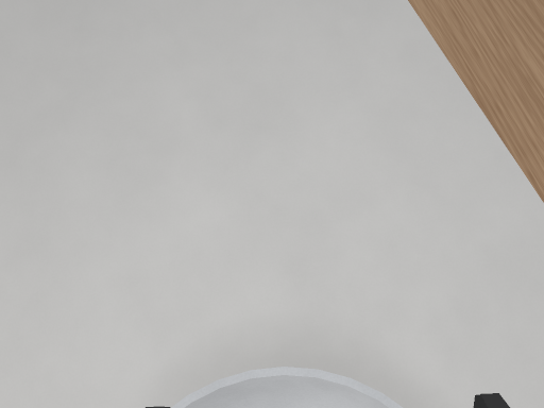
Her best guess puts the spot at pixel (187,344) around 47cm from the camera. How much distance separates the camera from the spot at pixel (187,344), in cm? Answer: 22.4
